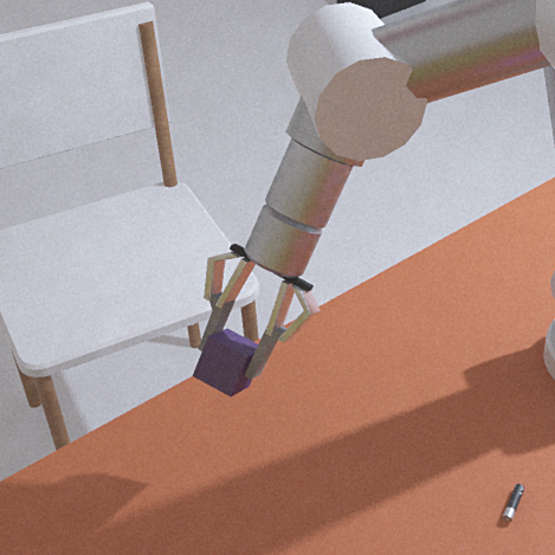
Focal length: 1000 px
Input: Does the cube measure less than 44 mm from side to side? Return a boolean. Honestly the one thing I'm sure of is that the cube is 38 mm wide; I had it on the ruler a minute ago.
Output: True
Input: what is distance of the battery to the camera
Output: 803 mm
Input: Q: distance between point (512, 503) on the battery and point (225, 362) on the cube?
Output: 256 mm
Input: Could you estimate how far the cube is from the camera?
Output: 779 mm
